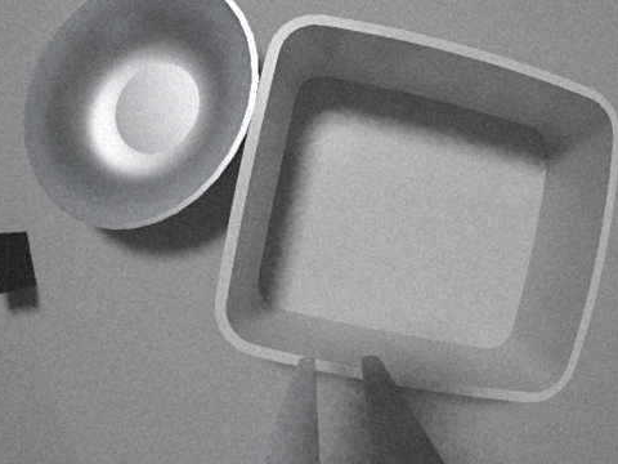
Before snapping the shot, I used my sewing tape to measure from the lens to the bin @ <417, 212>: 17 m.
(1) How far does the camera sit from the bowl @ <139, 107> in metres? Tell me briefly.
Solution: The camera is 0.25 m from the bowl @ <139, 107>.
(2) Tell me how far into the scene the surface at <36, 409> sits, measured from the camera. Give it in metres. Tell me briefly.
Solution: Approximately 0.27 m.
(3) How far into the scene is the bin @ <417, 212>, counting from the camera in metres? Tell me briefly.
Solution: Roughly 0.24 m. The 17 m figure must have the wrong number or unit.
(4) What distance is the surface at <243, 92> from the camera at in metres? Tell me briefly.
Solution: I'd estimate 0.23 m.
